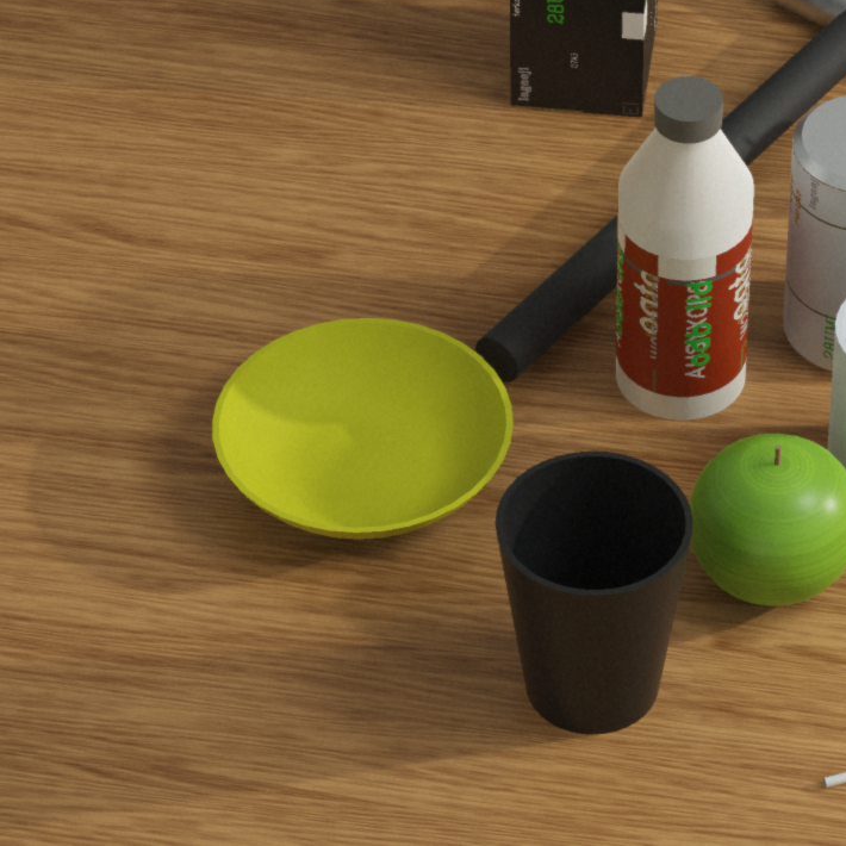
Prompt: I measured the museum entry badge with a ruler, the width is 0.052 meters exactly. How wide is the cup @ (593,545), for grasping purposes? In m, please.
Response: Approx. 0.07 meters.

